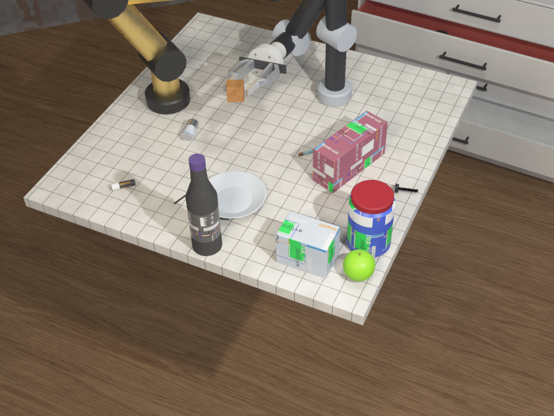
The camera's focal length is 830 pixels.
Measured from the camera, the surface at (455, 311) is 270 cm away.
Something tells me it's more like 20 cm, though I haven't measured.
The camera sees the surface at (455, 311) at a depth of 270 cm.
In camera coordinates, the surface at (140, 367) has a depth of 258 cm.
